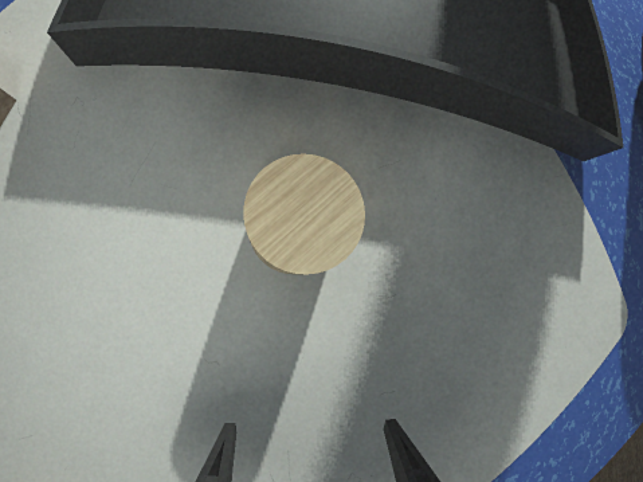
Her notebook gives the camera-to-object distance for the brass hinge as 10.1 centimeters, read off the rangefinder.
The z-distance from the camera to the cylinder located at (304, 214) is 10.1 centimeters.
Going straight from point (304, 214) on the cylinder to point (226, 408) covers 8.2 centimeters.
